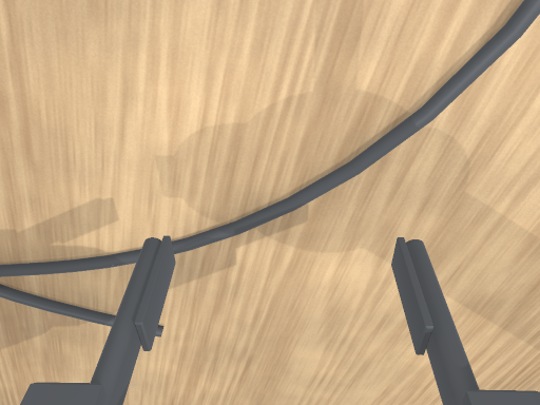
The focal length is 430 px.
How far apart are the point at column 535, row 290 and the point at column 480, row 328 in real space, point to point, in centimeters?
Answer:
3.8
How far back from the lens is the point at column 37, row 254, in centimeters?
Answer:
22.5
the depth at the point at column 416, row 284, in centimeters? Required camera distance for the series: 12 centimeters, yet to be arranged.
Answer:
12.8
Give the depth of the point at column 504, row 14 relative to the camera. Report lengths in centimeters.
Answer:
14.1
